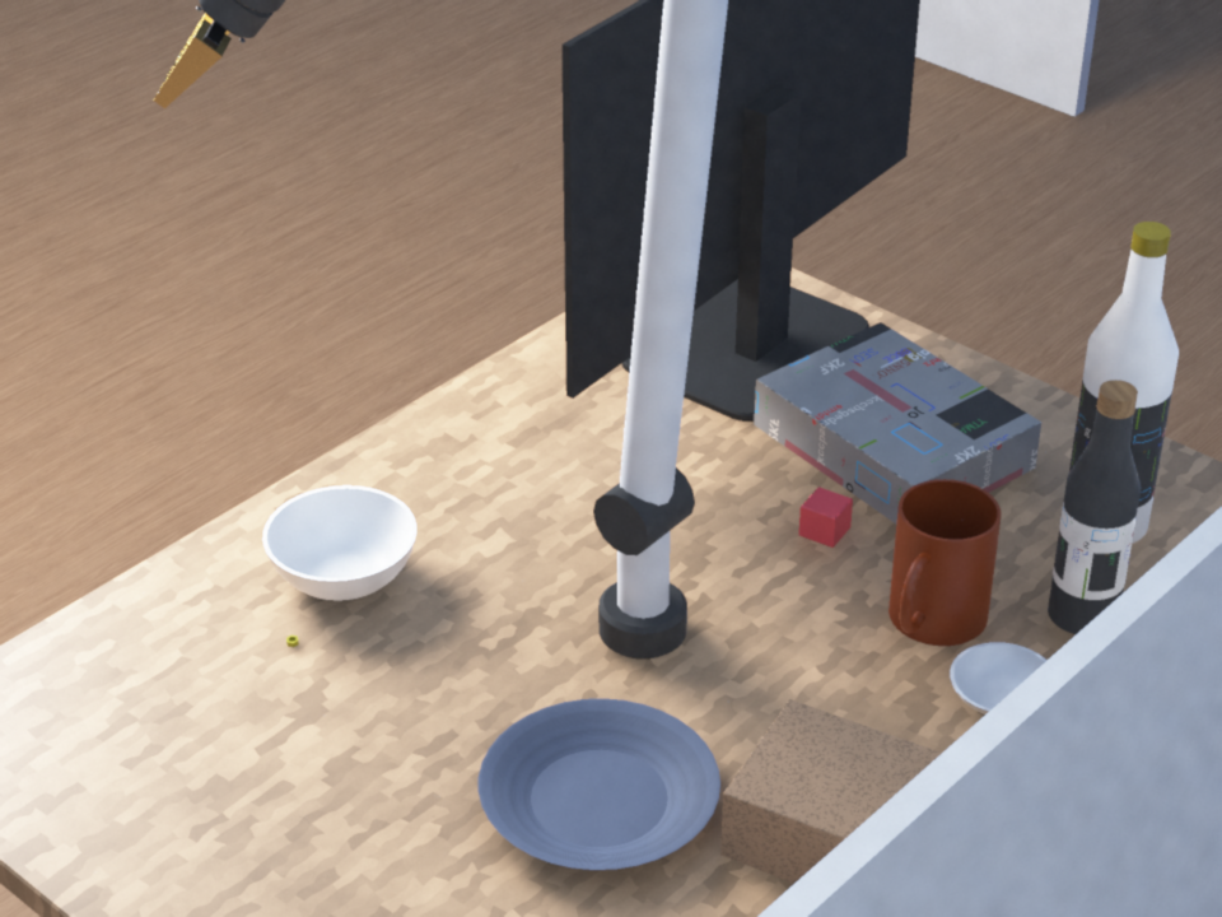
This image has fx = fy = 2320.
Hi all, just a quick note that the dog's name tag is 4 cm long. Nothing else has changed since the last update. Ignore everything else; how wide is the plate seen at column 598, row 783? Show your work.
Depth ~ 178.3 cm
Opposite edges: (479, 783), (719, 783)
Apparent size = 719 - 479 = 240 px
Physical size = depth * apparent size / focal length = 178.3 * 240 / 2320 = 18.4 cm
